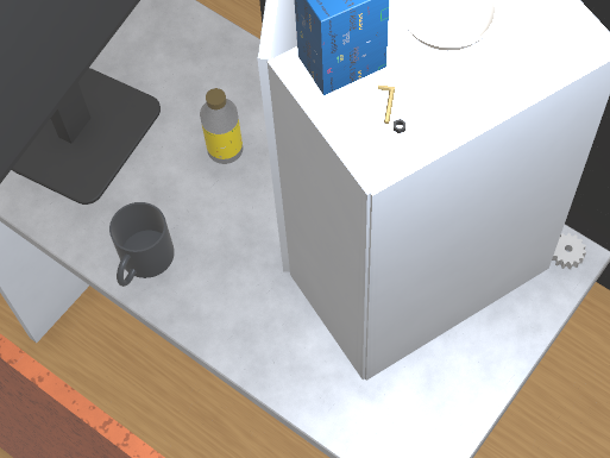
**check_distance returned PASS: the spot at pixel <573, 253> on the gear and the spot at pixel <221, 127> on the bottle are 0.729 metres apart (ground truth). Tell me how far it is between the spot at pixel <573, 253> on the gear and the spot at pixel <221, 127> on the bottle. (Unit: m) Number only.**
0.729

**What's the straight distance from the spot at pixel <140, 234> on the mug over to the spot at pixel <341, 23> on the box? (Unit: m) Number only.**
0.943

